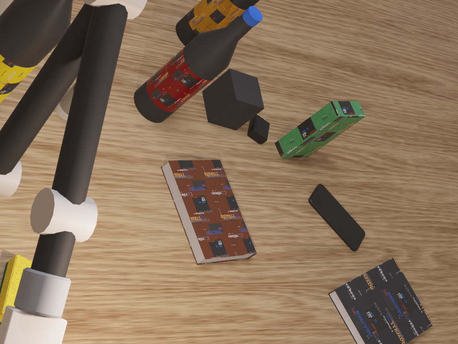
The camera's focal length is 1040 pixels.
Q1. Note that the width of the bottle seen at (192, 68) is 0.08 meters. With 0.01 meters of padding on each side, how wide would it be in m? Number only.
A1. 0.1

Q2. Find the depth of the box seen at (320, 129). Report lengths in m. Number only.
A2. 2.18

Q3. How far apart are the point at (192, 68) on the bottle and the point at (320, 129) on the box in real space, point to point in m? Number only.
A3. 0.38

